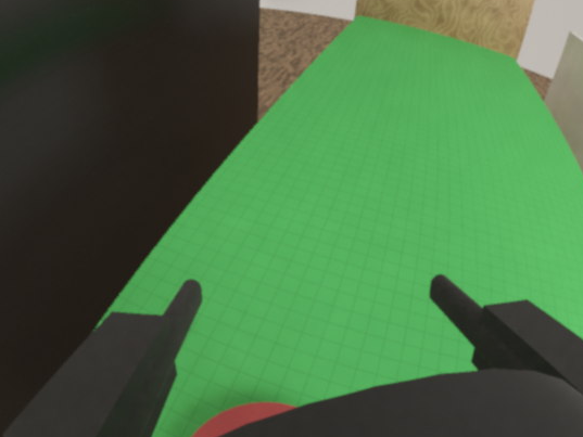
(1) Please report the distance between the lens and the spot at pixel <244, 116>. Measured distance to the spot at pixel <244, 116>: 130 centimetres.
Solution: 130 centimetres
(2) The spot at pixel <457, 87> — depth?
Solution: 64.1 centimetres
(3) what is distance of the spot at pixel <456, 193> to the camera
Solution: 39.7 centimetres
